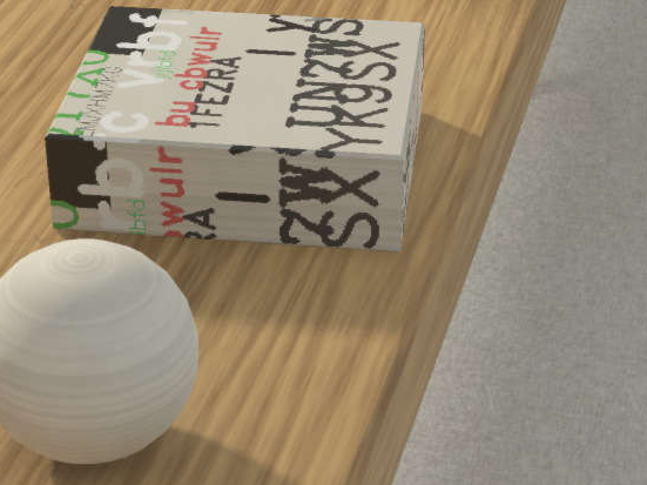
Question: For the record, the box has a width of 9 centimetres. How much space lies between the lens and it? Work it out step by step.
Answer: Actual span = 9.0 cm, as given
Opposite edges: (57, 113), (415, 138)
Span in pixels = √((415 − 57)² + (138 − 113)²) = 359 px
Focal length ≈ 1830 px
Distance from the camera = focal length × actual span / span in pixels = 1830 × 9.0 / 359 = 45.9 cm
